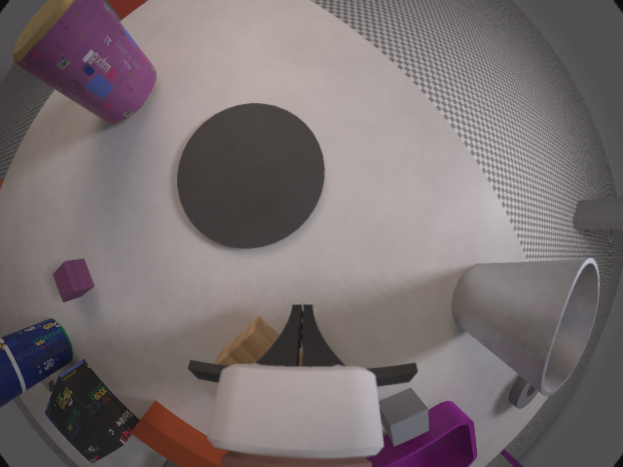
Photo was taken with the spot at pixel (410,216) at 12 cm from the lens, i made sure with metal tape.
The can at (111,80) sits 6.9 cm from the camera.
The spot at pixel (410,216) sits 12 cm from the camera.
